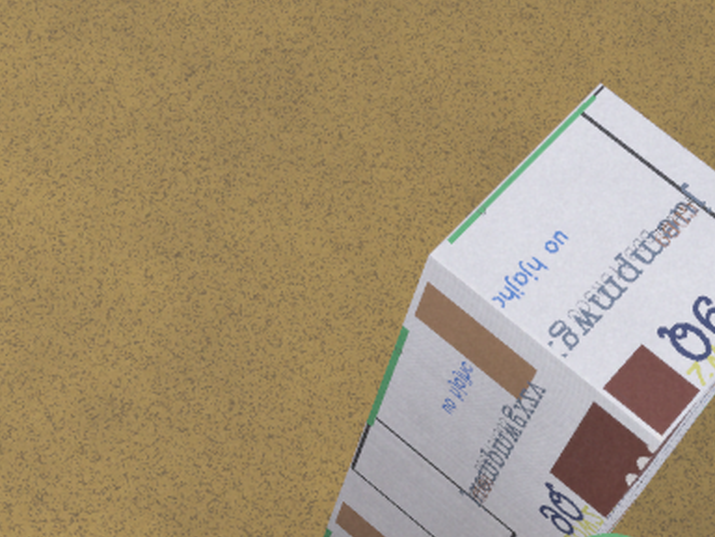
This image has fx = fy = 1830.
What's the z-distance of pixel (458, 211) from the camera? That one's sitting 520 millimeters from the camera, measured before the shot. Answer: 520 millimeters
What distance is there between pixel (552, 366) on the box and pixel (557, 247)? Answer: 23 millimeters
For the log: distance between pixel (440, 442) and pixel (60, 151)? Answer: 182 millimeters
